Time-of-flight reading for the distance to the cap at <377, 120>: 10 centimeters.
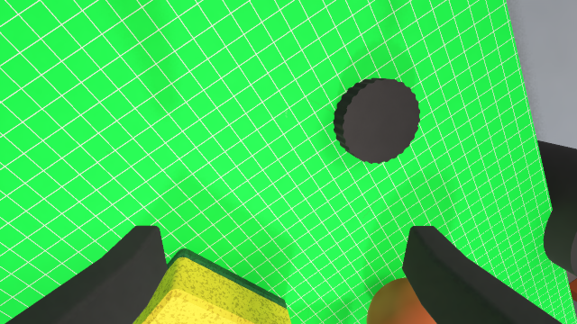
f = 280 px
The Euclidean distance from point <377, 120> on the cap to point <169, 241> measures 9 centimeters.
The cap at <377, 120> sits 10 centimeters from the camera.
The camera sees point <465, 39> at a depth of 11 centimeters.
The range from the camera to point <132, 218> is 10 centimeters.
